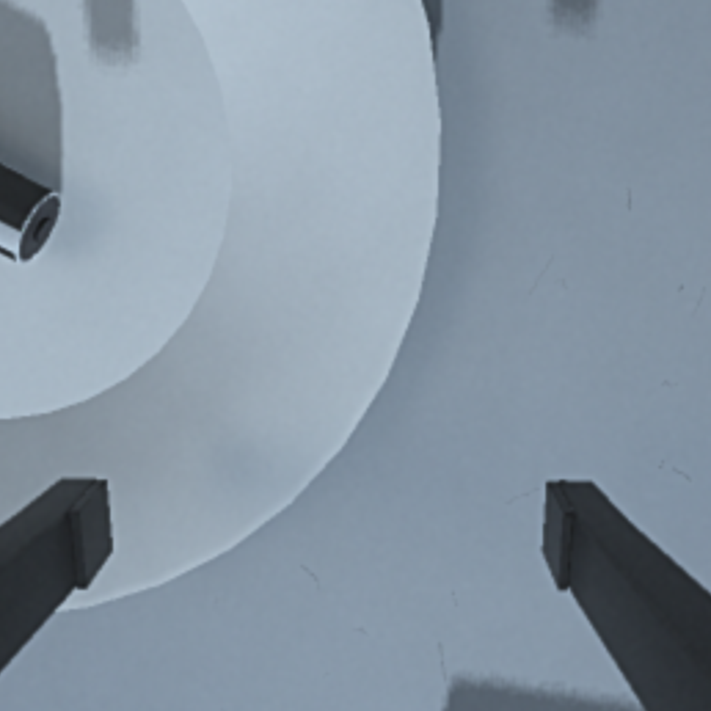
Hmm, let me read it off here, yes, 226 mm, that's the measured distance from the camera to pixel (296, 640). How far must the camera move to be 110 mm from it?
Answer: 116 mm
